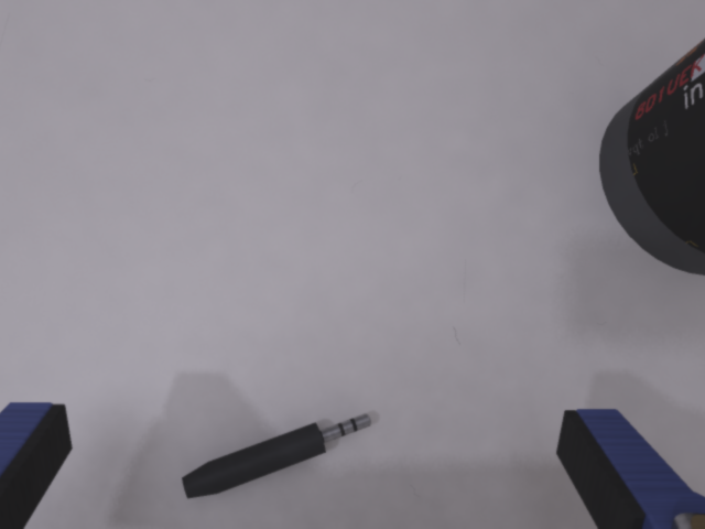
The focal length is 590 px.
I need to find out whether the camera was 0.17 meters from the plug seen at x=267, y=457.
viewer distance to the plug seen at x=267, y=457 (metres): 0.148
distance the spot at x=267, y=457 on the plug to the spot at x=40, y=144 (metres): 0.108
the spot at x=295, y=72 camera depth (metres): 0.186
